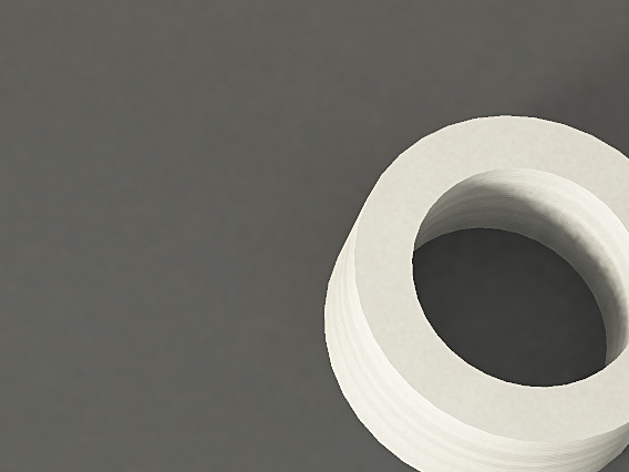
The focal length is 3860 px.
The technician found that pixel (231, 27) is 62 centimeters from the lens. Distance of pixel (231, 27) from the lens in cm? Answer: 62 centimeters
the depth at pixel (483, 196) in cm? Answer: 60.2 centimeters
